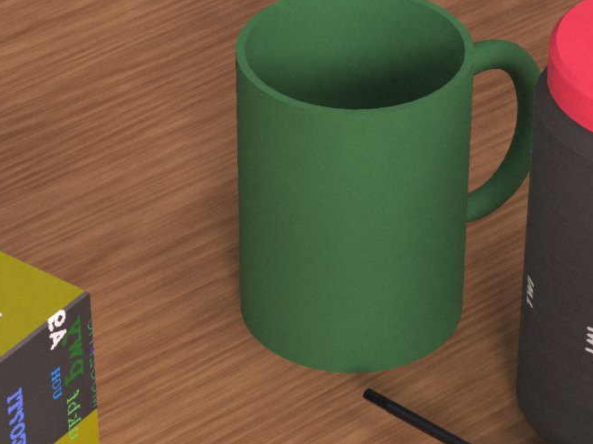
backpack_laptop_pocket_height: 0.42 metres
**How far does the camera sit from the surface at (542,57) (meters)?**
The distance between the lens and the surface at (542,57) is 1.006 metres.

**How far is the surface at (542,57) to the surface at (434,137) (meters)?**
In the real scene, the surface at (542,57) and the surface at (434,137) are separated by 0.213 metres, point to point.

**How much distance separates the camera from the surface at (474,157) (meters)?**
The camera is separated from the surface at (474,157) by 0.951 metres.

